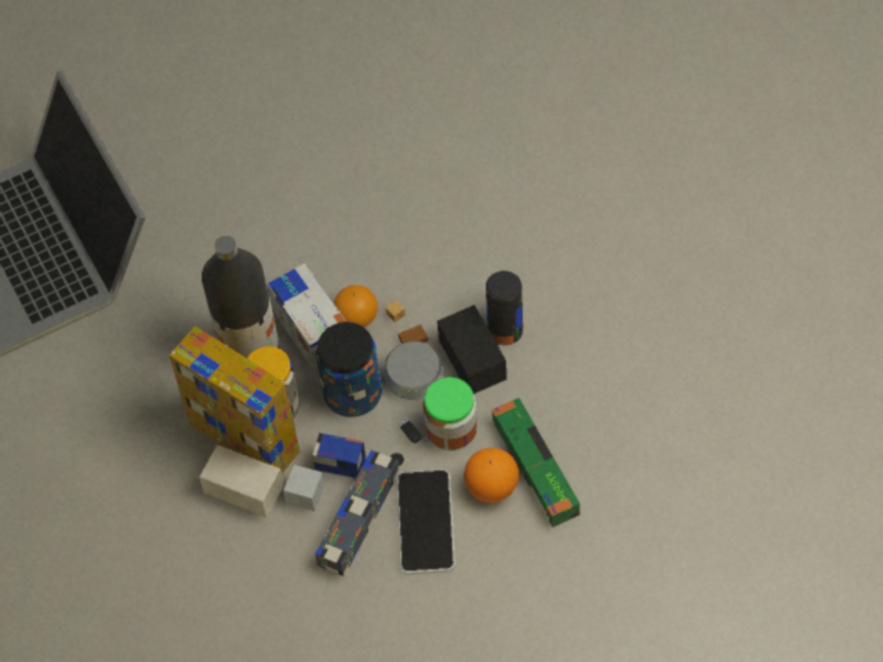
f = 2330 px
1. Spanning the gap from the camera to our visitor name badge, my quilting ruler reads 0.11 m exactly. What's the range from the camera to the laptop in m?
3.6
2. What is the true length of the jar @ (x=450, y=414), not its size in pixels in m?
0.11
